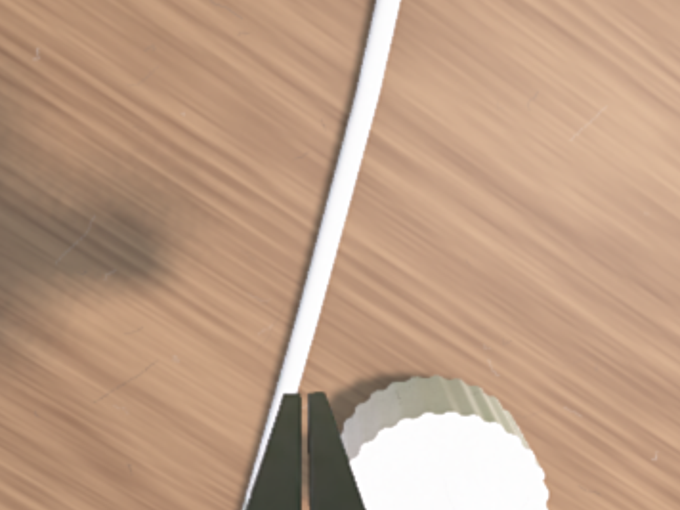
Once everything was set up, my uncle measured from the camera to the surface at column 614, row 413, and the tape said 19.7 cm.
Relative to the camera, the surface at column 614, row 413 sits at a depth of 19.7 cm.
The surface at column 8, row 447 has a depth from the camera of 19.3 cm.
